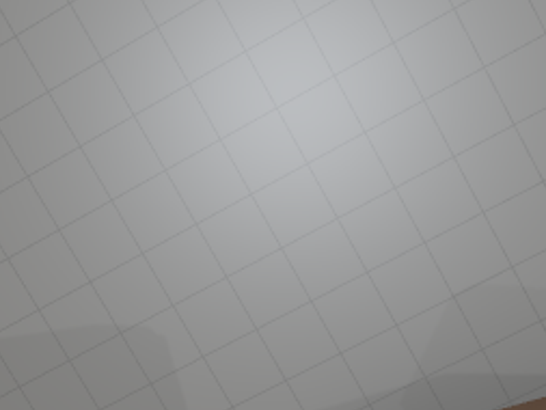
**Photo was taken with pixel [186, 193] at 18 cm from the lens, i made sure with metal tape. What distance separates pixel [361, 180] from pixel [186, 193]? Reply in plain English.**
I get 2.9 cm.

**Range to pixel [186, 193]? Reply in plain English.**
That's given as 18 cm.

